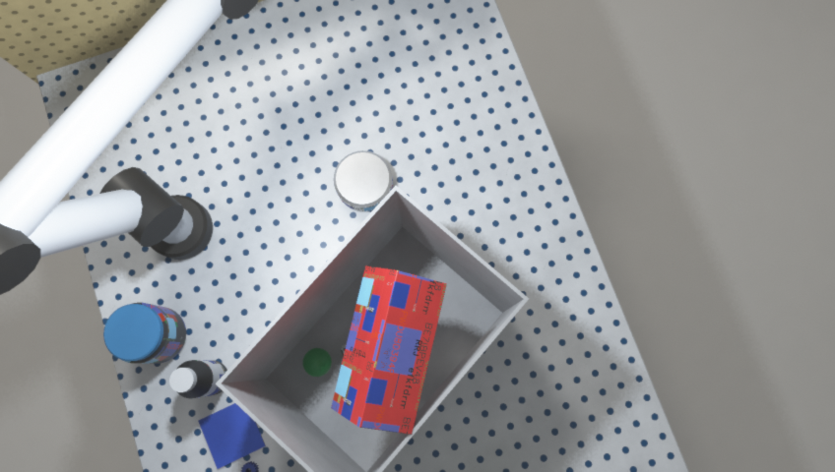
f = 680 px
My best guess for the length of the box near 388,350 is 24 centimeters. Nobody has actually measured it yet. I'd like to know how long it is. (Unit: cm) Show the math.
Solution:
Distance from the camera ≈ 72.5 cm
Endpoints: (369, 428), (406, 273)
Size in pixels = √((406 - 369)² + (428 - 273)²) = 159 px
True size = distance from the camera · size in pixels / focal length = 72.5 · 159 / 680 = 17.0 cm
